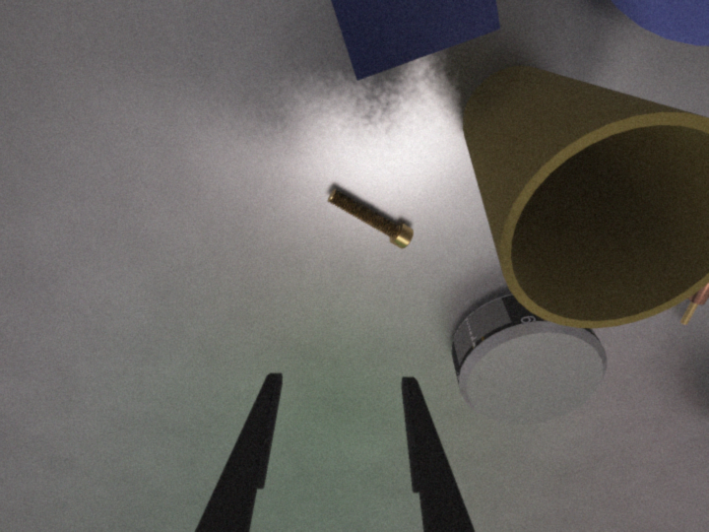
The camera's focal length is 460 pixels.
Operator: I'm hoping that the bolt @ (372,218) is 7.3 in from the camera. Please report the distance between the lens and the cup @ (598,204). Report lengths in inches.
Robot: 6.9 in.
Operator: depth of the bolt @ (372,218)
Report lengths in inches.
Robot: 9.3 in.
